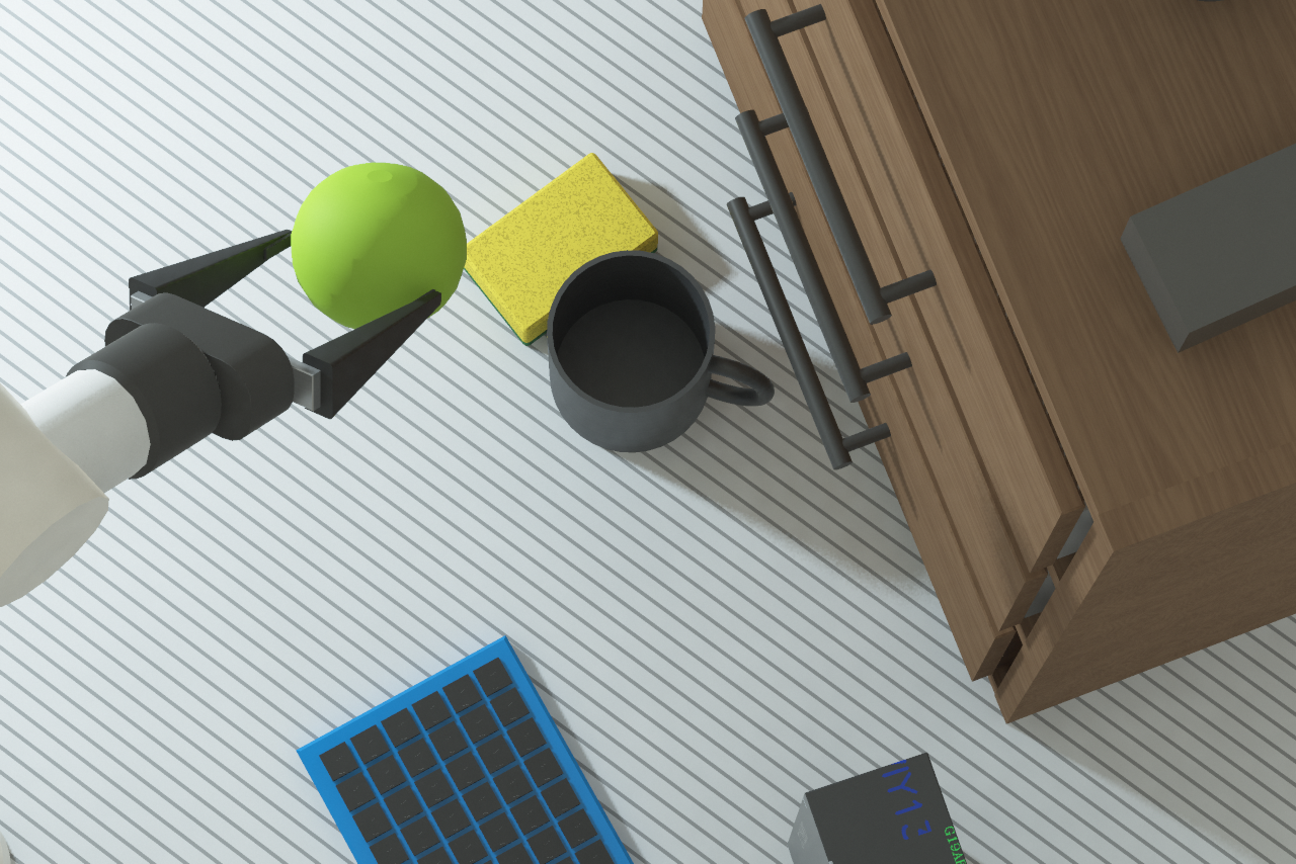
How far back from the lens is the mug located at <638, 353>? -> about 2.18 m
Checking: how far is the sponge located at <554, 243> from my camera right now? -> about 2.16 m
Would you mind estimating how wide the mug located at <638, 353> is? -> about 0.1 m
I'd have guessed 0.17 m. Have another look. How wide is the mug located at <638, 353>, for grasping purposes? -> about 0.1 m
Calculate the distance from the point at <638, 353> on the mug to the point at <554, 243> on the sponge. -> about 0.08 m
